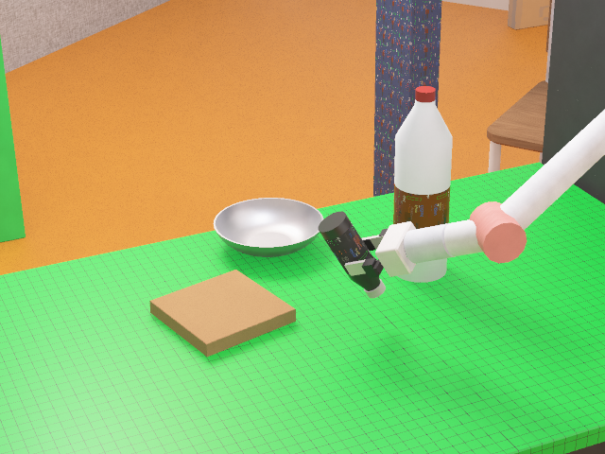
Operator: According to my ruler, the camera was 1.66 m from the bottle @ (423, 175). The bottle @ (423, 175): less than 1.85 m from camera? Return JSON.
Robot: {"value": true}
